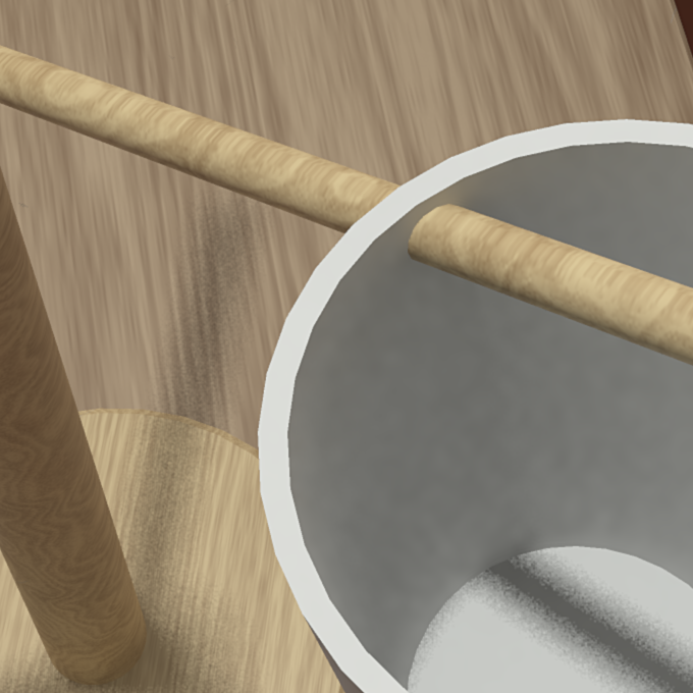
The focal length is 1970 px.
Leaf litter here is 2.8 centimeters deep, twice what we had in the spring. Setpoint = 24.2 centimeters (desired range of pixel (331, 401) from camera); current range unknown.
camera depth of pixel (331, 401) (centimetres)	21.8
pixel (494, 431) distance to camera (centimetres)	25.7
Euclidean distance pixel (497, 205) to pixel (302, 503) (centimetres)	4.2
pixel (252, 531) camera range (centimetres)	51.3
